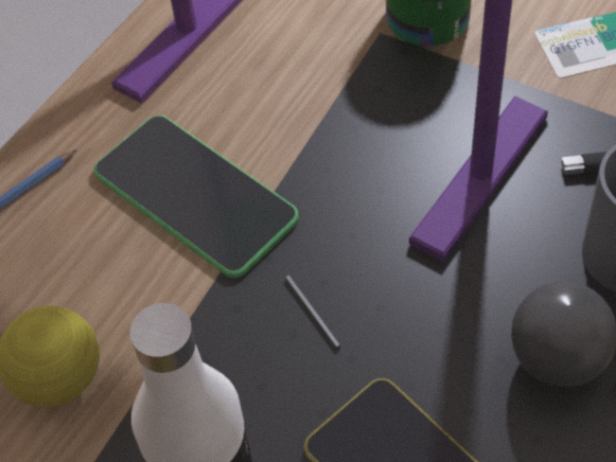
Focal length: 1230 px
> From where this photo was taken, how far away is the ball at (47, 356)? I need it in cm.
~80.1 cm.
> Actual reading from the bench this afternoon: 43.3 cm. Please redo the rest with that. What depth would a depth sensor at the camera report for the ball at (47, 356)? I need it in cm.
43.3 cm.
